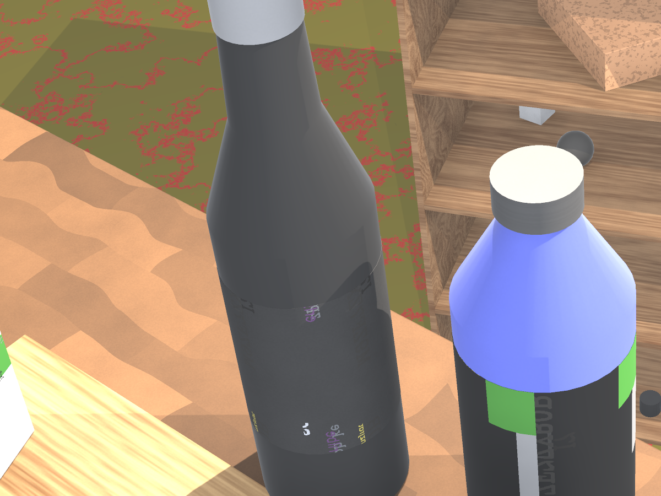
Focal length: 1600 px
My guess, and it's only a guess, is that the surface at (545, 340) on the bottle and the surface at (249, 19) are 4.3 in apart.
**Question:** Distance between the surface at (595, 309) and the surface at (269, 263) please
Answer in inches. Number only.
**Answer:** 4.3

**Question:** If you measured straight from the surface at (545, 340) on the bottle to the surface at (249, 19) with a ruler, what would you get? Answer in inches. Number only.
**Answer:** 5.5

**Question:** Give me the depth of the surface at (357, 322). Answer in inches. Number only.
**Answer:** 22.4

